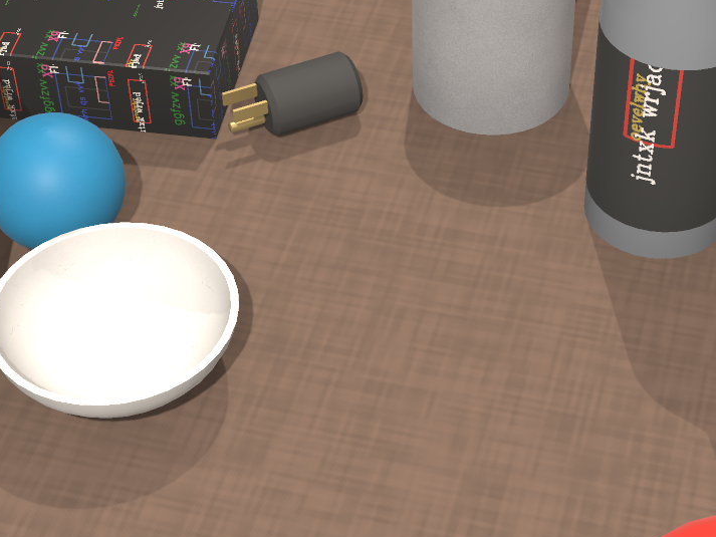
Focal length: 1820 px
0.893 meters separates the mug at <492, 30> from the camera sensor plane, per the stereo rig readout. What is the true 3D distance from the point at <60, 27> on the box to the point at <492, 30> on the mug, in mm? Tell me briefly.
Straight line: 225 millimeters.
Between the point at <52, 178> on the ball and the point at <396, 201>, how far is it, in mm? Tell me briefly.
It comes to 173 millimeters.
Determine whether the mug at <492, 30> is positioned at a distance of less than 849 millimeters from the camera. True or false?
False
